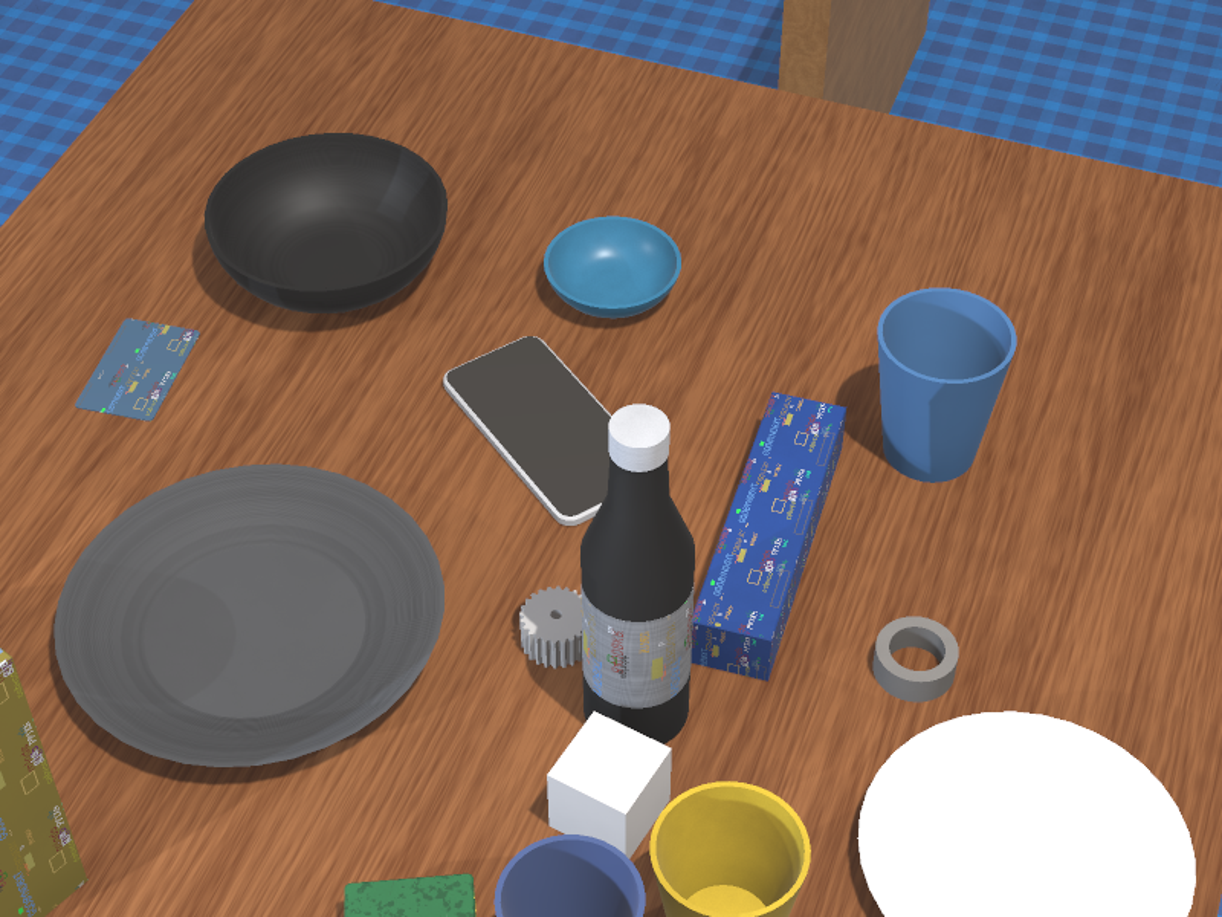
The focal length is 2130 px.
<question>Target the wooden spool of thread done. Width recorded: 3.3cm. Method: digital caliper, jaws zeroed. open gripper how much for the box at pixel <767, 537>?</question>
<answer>About 5.2cm</answer>
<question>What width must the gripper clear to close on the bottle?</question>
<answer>About 5.8cm</answer>
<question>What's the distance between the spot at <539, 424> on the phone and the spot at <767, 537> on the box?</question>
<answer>About 18.6cm</answer>
